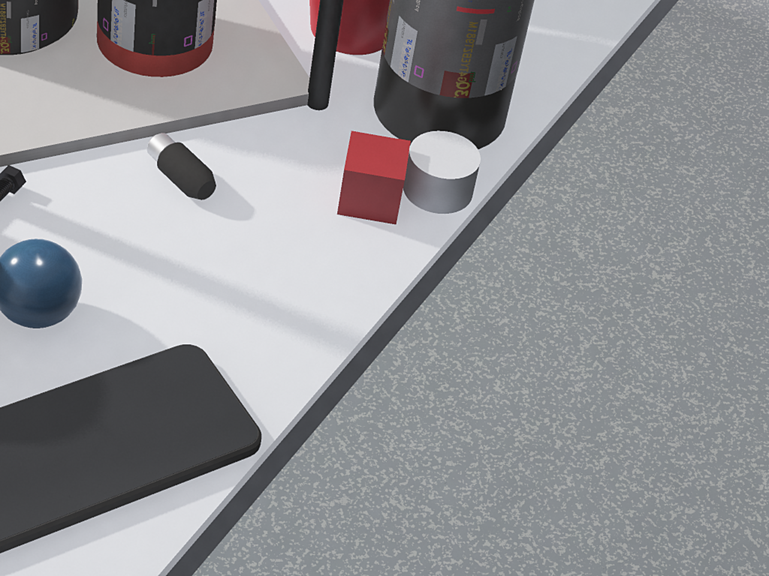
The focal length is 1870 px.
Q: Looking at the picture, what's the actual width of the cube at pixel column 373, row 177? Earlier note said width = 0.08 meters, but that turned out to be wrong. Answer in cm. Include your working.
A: Distance from the camera ≈ 96.5 cm
Edge pixels: (343, 172), (403, 182)
Apparent span = √((403 − 343)² + (182 − 172)²) = 61 px
True span = distance from the camera × apparent span ÷ focal length = 96.5 × 61 ÷ 1870 = 3.1 cm
